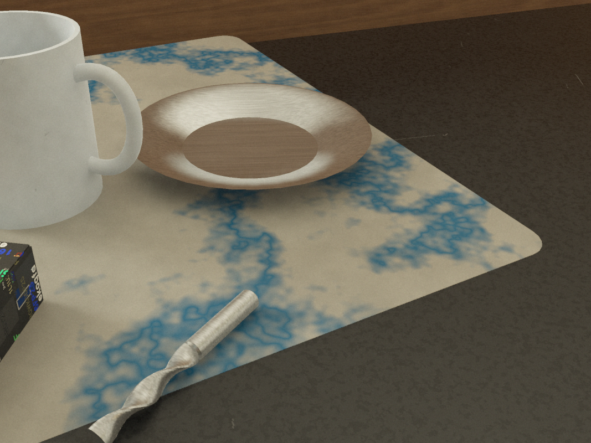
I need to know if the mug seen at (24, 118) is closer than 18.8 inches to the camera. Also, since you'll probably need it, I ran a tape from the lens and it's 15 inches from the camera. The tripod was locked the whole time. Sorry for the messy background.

yes

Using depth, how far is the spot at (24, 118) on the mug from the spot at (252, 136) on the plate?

Straight line: 7.2 inches.

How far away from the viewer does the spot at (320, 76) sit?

25.1 inches.

